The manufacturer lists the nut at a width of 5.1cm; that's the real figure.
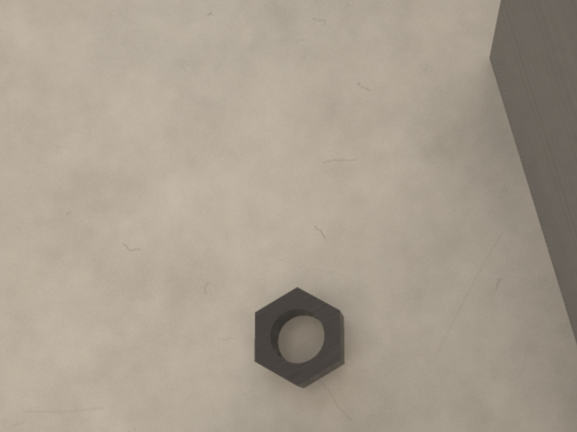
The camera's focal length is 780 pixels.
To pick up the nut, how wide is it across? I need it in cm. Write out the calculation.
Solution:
True span = 5.1 cm (as stated)
Answer: 5.1 cm
